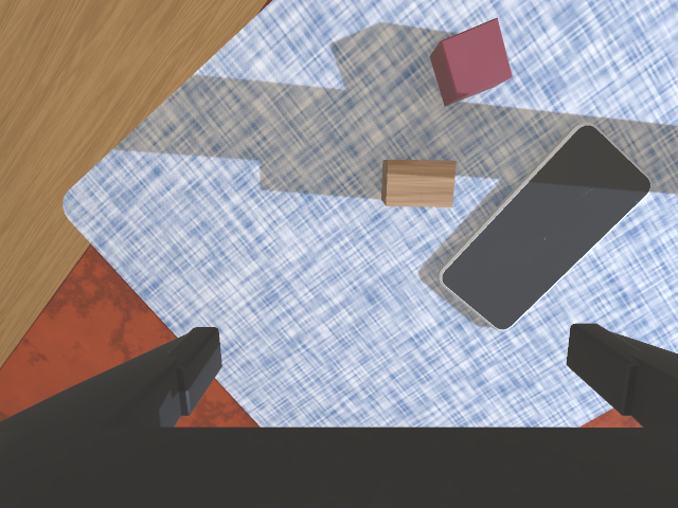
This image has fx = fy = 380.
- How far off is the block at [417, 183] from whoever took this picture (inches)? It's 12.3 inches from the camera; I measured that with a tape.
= 12.3
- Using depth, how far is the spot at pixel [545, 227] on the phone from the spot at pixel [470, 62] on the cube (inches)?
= 6.6
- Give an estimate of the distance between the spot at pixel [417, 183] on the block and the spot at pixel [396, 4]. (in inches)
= 6.5
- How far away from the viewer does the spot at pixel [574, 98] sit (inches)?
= 13.6
